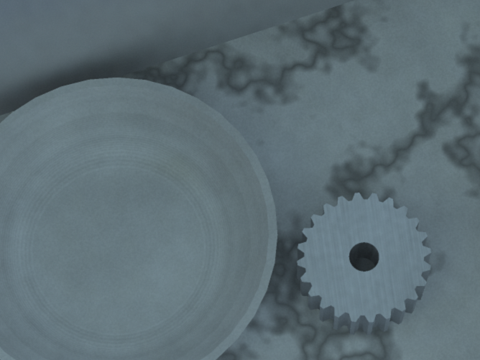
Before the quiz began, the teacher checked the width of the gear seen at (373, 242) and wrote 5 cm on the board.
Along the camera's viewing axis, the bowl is 66 cm out.
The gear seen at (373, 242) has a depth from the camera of 64 cm.
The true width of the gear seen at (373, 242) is 5 cm.
